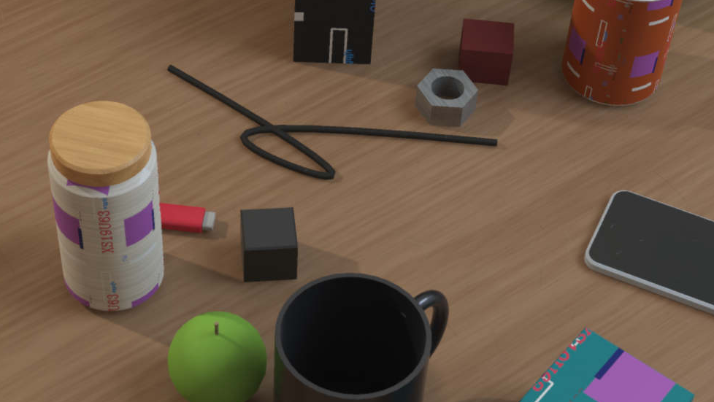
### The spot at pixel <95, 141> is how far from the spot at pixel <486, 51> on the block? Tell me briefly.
Just about 0.342 meters.

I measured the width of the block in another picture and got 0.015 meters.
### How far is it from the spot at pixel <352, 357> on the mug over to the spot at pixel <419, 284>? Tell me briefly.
Around 0.098 meters, point to point.

